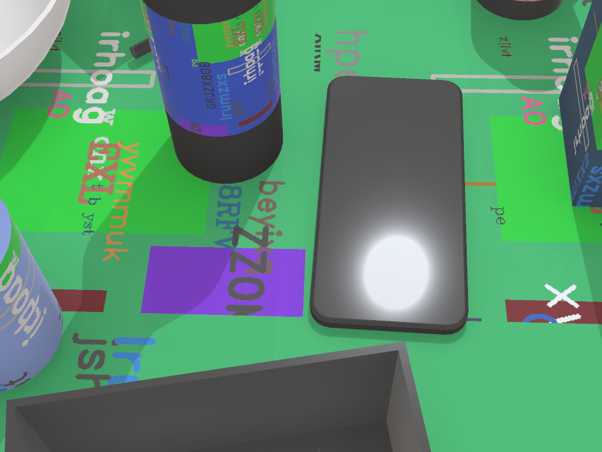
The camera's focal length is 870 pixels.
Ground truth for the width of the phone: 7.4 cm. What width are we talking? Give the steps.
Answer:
Physical size ≈ 7.4 cm (from the question)
So the width is 7.4 cm.
